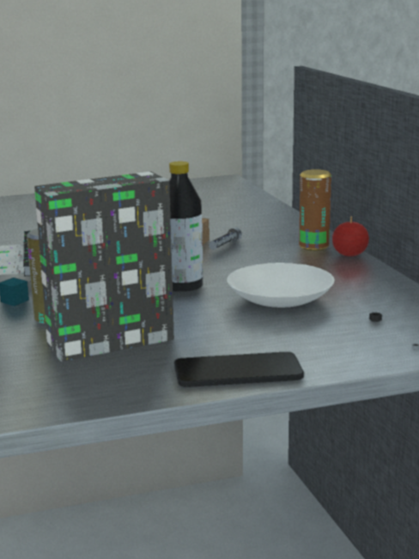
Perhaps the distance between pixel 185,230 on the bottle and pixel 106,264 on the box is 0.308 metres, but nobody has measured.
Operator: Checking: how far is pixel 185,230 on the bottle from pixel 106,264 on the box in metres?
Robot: 0.258
